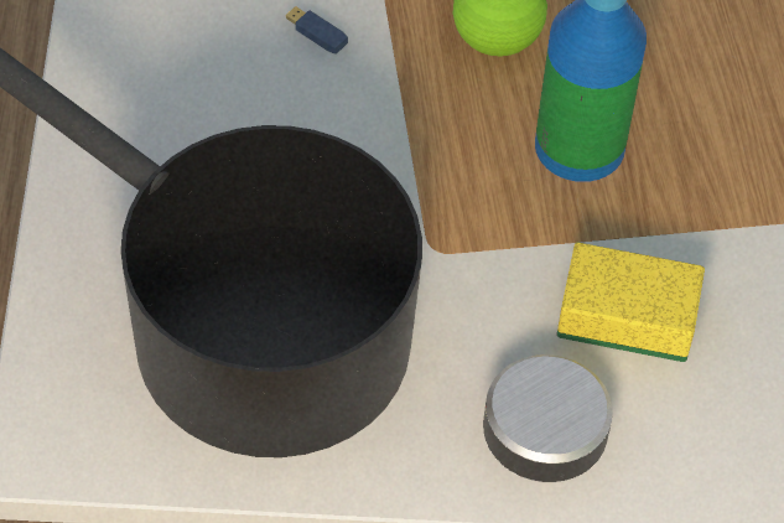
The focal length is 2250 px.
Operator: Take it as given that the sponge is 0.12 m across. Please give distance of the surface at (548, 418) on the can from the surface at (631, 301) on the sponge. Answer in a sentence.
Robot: The vector from the surface at (548, 418) on the can to the surface at (631, 301) on the sponge has a length of 0.15 m.
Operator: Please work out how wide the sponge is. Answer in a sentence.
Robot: The sponge has a width of 0.12 m.
